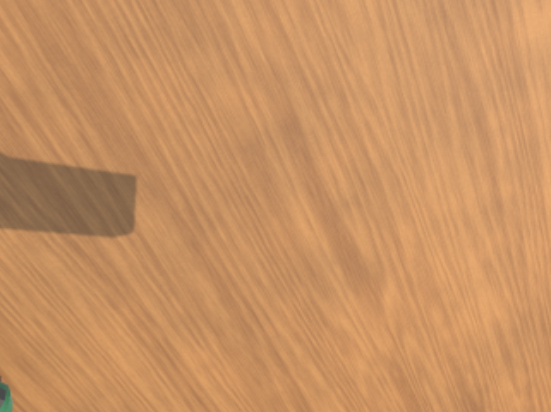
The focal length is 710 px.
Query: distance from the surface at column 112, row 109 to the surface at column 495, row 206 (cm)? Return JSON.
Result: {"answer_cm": 12.8}
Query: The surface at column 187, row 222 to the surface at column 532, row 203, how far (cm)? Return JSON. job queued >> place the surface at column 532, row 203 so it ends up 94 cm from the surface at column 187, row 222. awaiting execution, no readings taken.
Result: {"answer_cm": 11.9}
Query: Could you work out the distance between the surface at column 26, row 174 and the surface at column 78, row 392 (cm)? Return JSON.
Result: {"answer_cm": 7.9}
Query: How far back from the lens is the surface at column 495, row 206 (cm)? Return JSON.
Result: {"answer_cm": 23.8}
